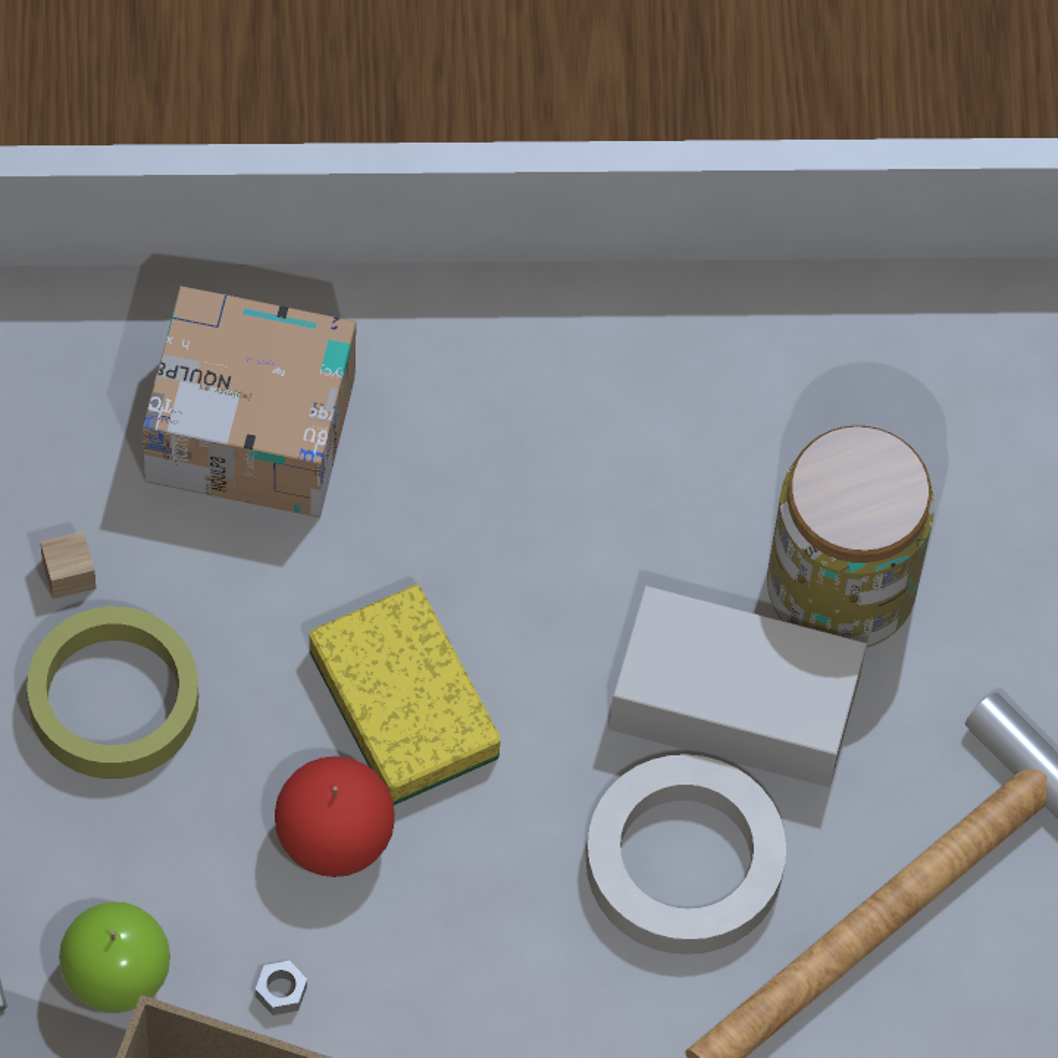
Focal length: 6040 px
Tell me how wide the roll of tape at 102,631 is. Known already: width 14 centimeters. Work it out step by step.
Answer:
Real size = 14.0 cm (from the question)
There's nothing to calculate: the width is 14.0 cm.
